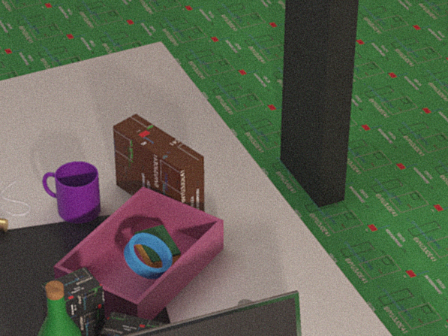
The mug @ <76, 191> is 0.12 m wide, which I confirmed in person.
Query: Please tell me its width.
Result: 0.12 m.
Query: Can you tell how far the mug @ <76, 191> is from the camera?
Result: 3.73 m.
